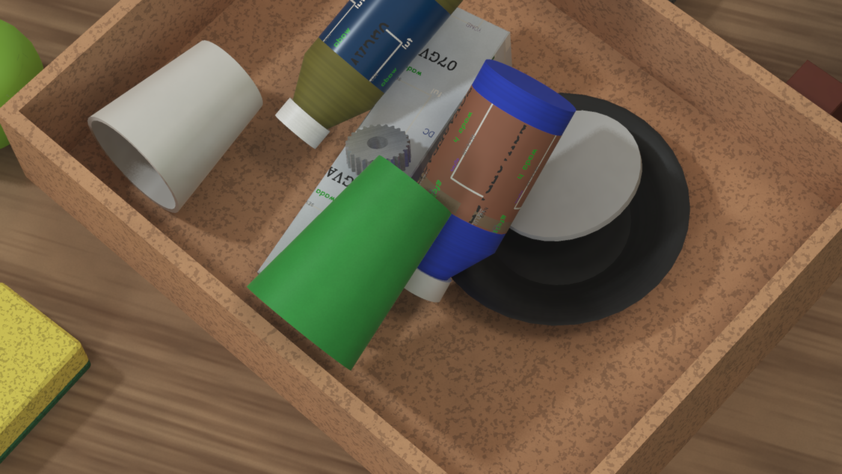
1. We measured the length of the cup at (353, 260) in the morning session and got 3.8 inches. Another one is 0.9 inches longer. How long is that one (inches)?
4.7 inches.
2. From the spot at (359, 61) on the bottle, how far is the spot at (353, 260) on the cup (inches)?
Approx. 5.6 inches.
